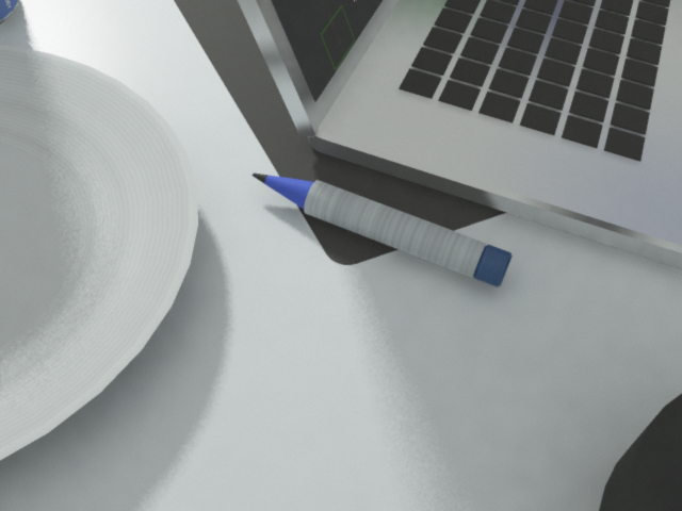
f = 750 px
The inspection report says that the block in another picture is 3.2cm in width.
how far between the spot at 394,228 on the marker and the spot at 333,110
around 7.3cm

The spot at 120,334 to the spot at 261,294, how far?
around 5.6cm

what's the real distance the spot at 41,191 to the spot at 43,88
around 5.3cm

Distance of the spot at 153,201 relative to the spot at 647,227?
around 19.5cm

